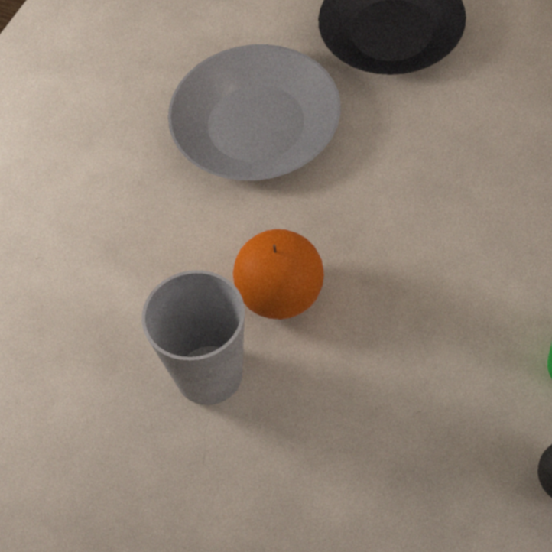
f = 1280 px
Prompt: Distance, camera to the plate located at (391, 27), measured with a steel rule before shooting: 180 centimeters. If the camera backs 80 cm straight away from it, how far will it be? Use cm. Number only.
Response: 260

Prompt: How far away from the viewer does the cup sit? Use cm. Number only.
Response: 152.9

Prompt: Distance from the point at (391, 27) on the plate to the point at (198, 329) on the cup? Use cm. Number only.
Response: 56

